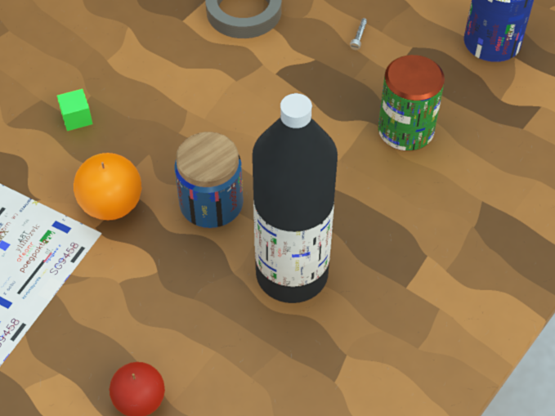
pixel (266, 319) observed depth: 124 cm.
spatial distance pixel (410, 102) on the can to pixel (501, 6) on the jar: 20 cm.
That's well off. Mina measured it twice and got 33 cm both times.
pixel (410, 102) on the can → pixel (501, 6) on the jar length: 33 cm.
